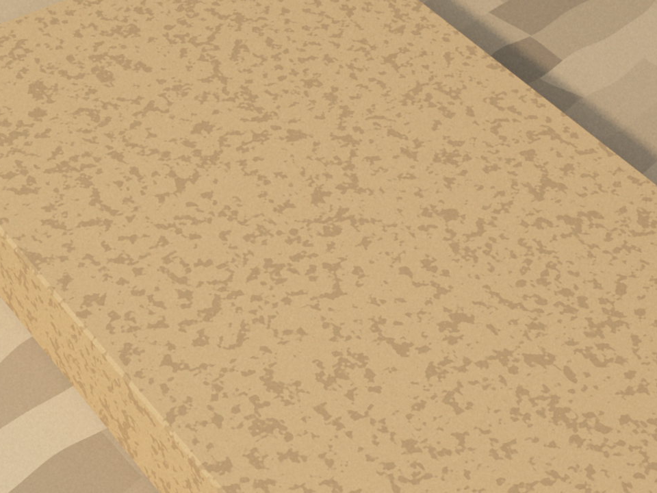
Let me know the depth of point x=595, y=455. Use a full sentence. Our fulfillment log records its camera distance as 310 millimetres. The distance from the camera to point x=595, y=455 is 310 millimetres.
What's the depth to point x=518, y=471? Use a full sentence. The camera is separated from point x=518, y=471 by 306 millimetres.
